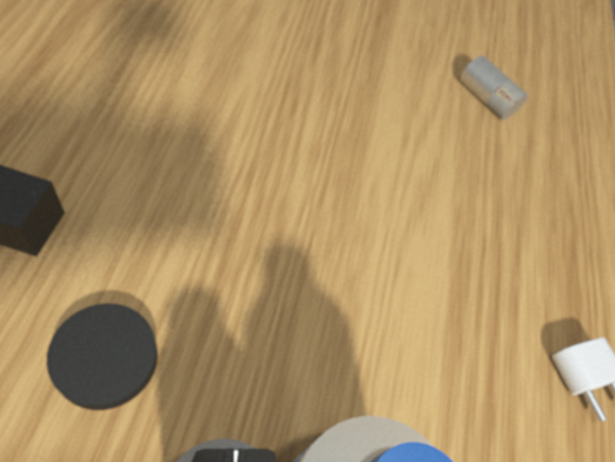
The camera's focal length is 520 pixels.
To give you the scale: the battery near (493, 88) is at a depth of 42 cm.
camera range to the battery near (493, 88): 42 cm
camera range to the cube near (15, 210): 28 cm
